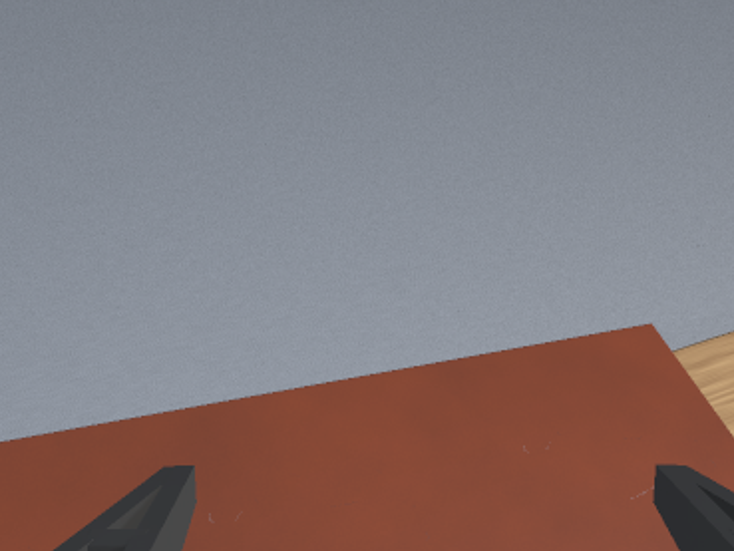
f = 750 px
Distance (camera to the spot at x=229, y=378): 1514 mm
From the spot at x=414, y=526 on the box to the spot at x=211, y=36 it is 2363 mm.
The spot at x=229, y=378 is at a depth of 1514 mm.
